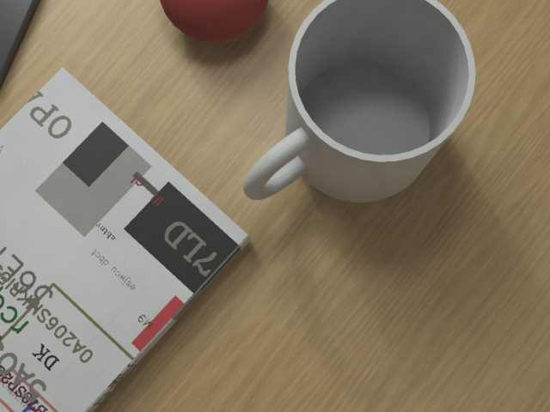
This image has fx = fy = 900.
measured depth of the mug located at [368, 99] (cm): 50.7
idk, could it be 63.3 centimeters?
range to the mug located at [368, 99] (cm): 50.7
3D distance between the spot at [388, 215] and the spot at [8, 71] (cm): 23.1
